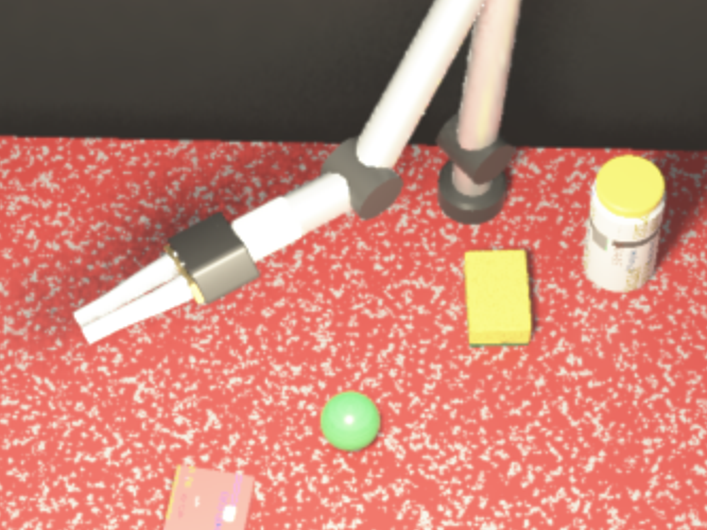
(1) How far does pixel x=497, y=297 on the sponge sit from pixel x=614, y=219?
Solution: A string stretched from pixel x=497, y=297 on the sponge to pixel x=614, y=219 would measure 0.15 m.
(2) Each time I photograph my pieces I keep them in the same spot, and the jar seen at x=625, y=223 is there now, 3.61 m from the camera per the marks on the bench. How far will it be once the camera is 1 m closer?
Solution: It works out to 2.61 m.
